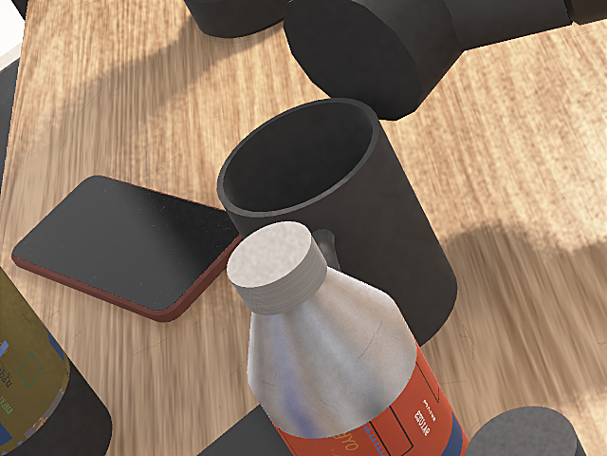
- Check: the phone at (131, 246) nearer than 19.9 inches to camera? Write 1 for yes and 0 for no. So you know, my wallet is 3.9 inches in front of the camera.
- 0
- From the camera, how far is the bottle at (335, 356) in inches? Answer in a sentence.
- Its depth is about 17.7 inches.
